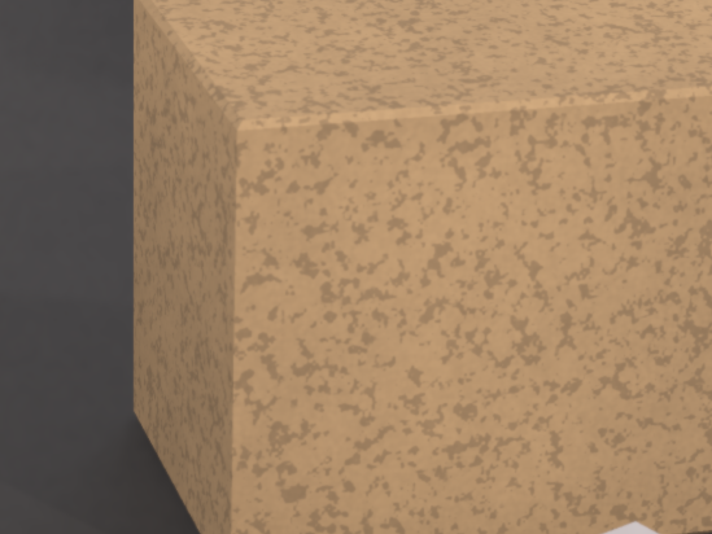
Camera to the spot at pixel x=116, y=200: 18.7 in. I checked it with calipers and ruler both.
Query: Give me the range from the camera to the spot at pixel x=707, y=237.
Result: 14.3 in
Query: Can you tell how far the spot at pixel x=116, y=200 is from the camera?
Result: 18.7 in
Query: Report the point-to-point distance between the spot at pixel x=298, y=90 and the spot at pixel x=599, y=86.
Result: 1.3 in
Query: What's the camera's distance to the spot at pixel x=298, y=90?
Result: 13.8 in
